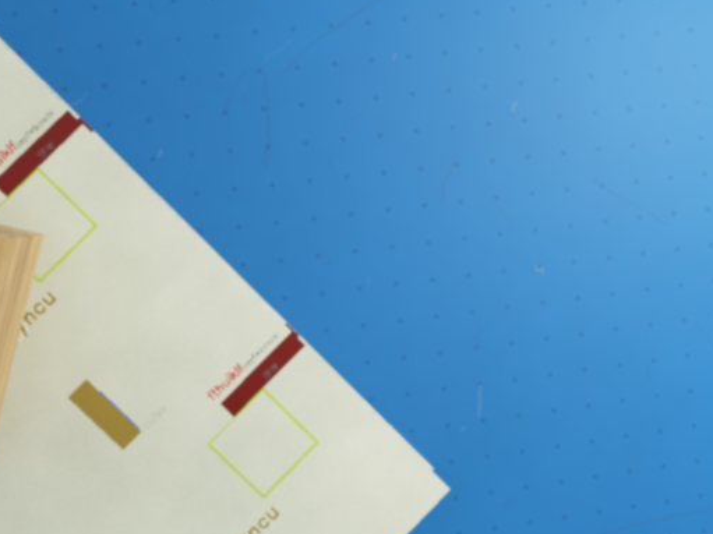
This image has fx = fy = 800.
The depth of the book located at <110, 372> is 23 cm.
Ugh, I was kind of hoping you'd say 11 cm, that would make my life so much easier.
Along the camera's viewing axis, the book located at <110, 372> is 23 cm out.
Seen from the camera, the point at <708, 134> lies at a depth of 28 cm.
